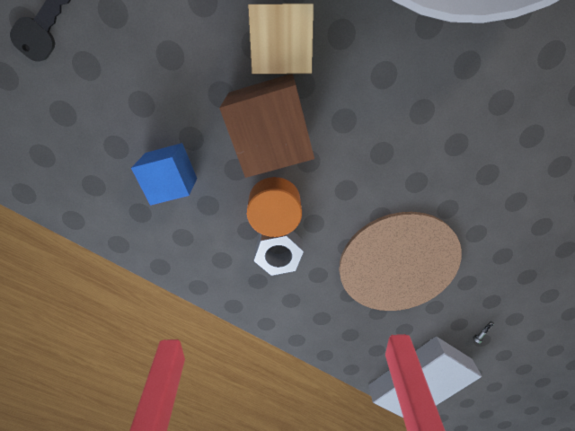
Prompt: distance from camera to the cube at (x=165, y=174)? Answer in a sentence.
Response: I'd estimate 21.4cm.

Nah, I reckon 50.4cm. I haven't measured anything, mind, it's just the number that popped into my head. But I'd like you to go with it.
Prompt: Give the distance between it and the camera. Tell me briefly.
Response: Roughly 21.4cm from the viewpoint.

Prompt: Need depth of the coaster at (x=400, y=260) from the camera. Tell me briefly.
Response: 28cm.

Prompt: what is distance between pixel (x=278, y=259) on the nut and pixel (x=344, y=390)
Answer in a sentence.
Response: It's about 190cm.

